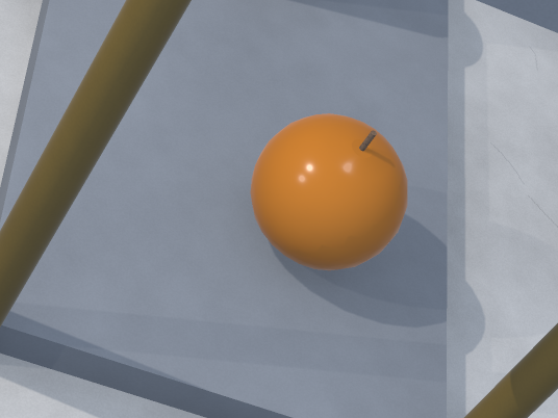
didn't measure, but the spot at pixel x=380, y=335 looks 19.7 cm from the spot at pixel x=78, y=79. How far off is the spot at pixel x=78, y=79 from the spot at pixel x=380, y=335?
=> approximately 16.3 cm
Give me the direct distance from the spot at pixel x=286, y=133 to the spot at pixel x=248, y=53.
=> approximately 9.5 cm
